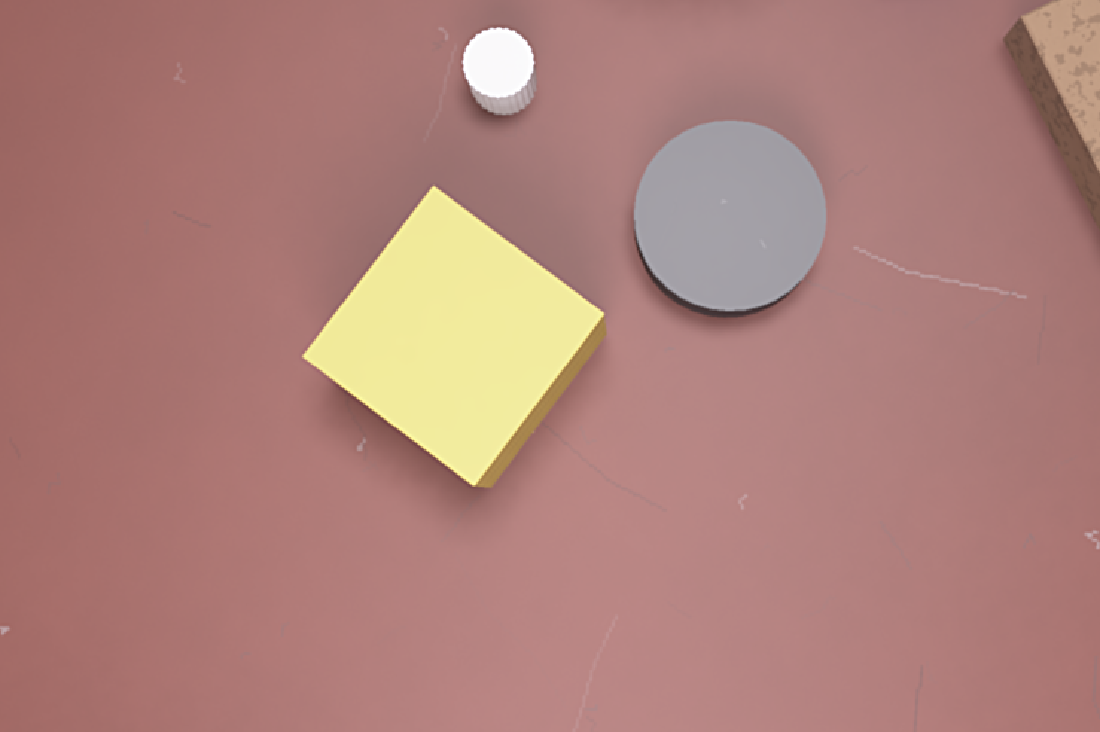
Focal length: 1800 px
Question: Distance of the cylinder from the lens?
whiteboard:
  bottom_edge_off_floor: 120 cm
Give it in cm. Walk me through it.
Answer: Real span: about 5.7 cm
Edge pixels: (634, 219), (825, 219)
Apparent span = 825 - 634 = 191 px
Depth = focal length * real span / apparent span = 1800 * 5.7 / 191 = 53.7 cm
